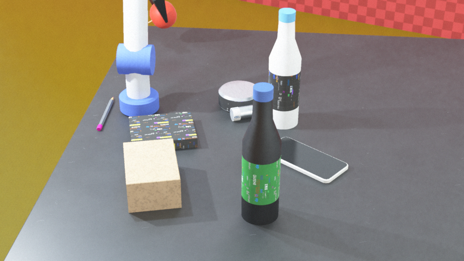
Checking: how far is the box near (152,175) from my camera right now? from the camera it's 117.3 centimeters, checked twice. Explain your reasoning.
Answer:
Distance: about 117.3 cm (from the question)
There's nothing to calculate: the depth is 117.3 cm.
